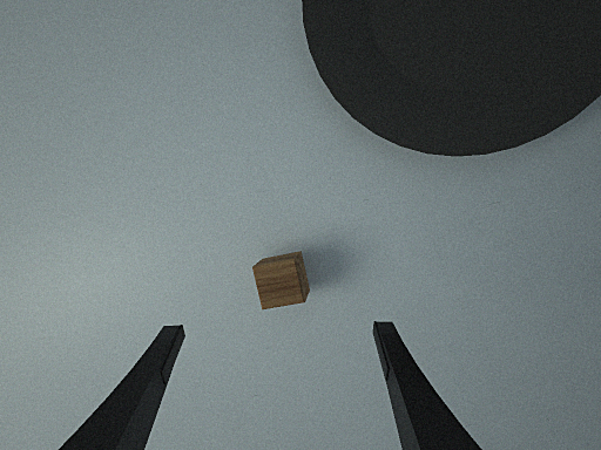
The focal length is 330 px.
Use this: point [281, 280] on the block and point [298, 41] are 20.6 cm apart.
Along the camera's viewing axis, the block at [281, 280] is 26.7 cm out.
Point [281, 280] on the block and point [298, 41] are 20.6 cm apart.
